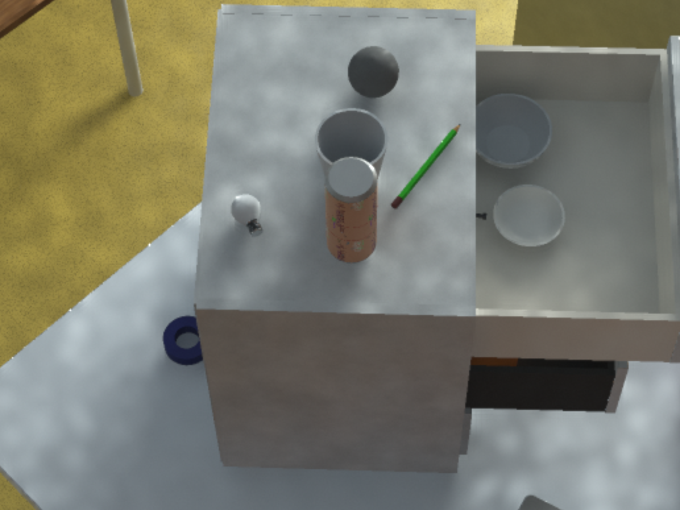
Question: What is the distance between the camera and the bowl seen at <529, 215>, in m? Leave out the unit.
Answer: 2.11

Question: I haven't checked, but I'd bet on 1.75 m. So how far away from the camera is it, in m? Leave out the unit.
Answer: 2.11

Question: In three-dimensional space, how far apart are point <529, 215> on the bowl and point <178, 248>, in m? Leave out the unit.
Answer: 0.54

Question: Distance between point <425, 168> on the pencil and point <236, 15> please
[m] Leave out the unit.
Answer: 0.3

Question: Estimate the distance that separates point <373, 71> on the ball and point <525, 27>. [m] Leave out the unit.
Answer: 0.96

